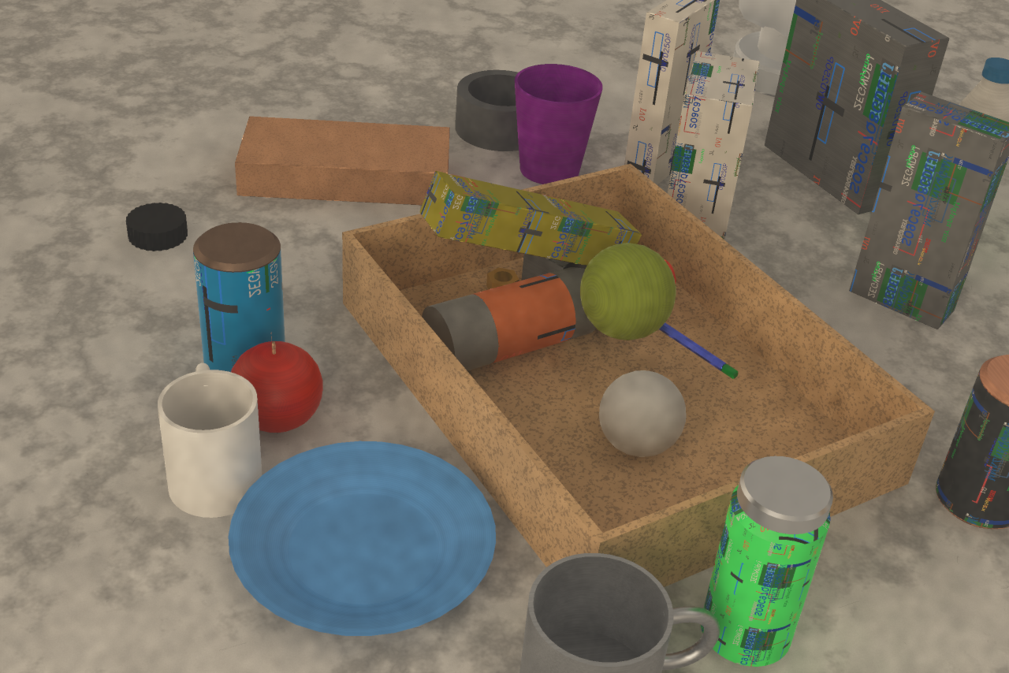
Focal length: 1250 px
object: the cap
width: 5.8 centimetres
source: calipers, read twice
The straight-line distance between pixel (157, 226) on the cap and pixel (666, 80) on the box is 55 centimetres.
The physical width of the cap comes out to 5.8 centimetres.
